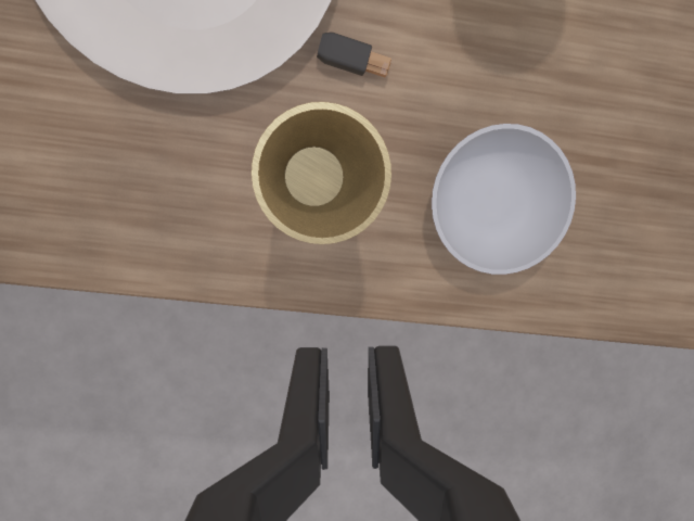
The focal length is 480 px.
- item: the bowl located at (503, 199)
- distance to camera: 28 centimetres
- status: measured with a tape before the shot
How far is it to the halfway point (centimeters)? Going by the figure you gave, it's 14 centimetres.
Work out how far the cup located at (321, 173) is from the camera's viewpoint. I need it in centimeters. The depth is 27 centimetres.
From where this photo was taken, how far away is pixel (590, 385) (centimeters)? The depth is 94 centimetres.
